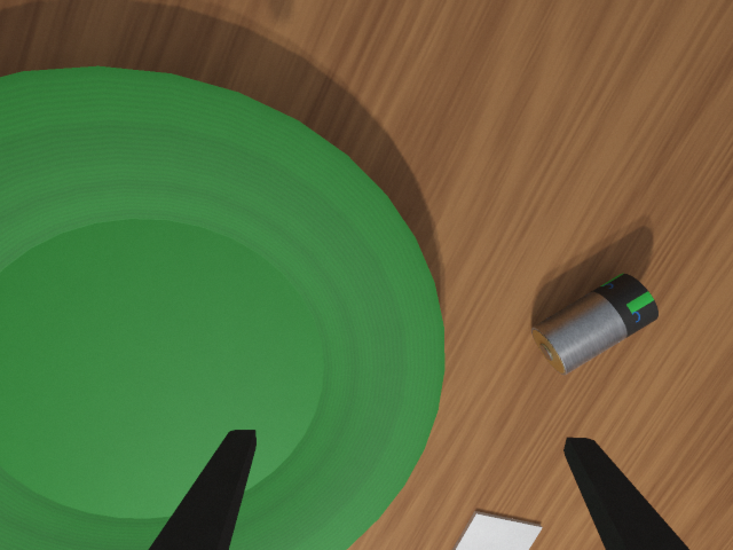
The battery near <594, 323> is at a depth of 9.1 inches.
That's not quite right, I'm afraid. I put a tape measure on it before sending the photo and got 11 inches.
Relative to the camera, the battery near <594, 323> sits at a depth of 11 inches.
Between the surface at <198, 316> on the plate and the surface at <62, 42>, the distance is 5 inches.
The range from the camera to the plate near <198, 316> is 9.9 inches.
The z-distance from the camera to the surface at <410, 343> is 10.5 inches.
